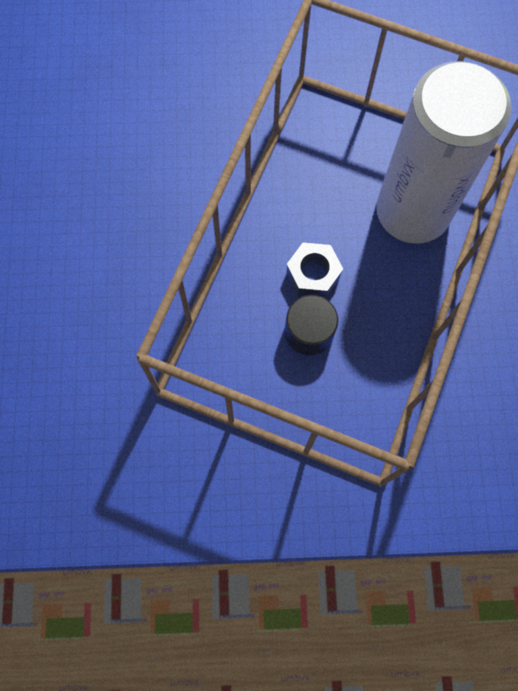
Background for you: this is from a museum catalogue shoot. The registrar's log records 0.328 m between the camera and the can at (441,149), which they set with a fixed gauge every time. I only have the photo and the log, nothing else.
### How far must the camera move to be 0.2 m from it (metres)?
0.128 m

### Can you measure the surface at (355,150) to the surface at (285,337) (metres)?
approx. 0.121 m

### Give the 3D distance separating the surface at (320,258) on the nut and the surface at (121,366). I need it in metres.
approx. 0.122 m

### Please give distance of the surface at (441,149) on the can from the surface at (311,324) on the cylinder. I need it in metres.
approx. 0.107 m

